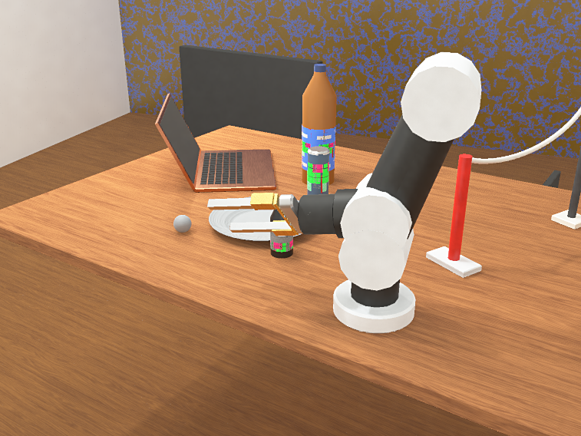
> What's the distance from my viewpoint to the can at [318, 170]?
155 cm or so.
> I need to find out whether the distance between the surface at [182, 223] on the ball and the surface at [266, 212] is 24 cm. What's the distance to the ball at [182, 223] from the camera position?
Somewhere near 141 cm.
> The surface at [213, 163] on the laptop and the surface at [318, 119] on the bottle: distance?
They're about 37 cm apart.
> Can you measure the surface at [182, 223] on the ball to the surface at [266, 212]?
22 cm or so.
